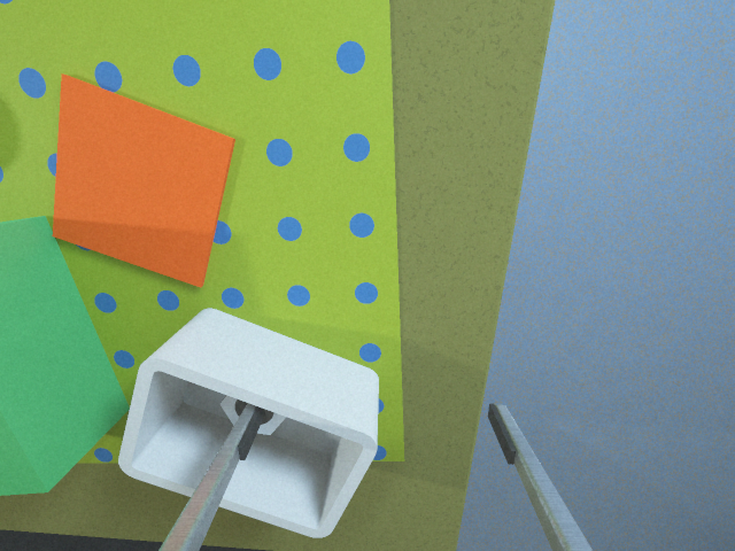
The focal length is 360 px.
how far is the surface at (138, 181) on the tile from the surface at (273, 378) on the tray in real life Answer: 0.113 m
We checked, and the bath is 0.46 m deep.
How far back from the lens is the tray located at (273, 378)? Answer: 0.163 m
